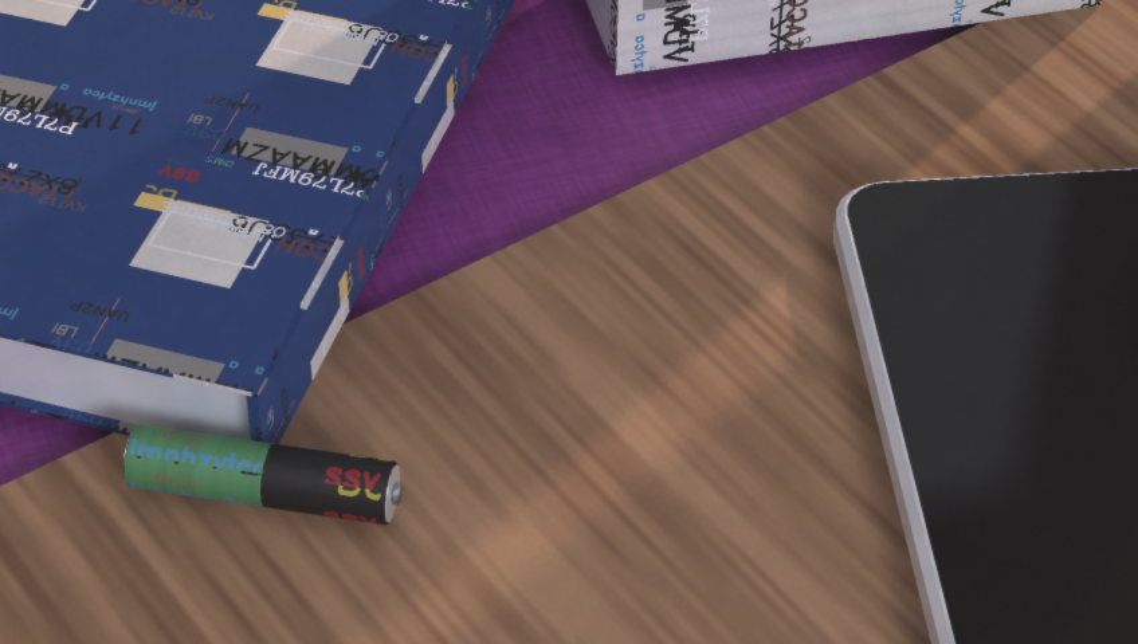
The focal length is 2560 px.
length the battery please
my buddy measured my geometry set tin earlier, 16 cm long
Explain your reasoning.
Distance from the camera ≈ 41.6 cm
Endpoints: (125, 454), (402, 494)
Apparent span = √((402 - 125)² + (494 - 454)²) = 280 px
Physical span = distance from the camera · apparent span / focal length = 41.6 · 280 / 2560 = 4.5 cm
